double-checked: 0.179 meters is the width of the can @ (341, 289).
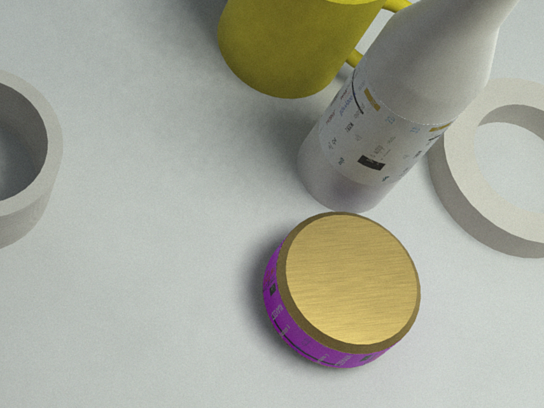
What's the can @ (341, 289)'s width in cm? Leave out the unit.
17.9
